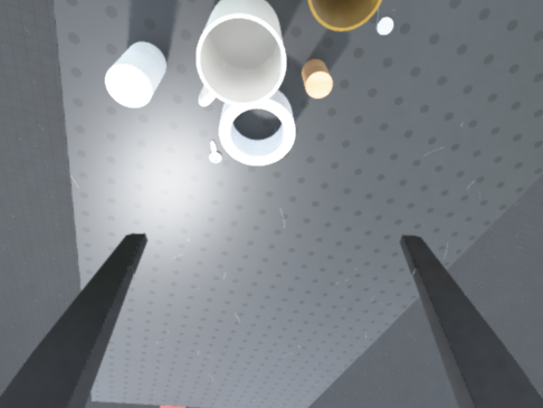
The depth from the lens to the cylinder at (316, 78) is 16.4 inches.
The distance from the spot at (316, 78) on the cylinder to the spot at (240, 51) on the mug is 4.2 inches.
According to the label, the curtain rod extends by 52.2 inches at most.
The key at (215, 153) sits 21 inches from the camera.
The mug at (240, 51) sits 17.1 inches from the camera.
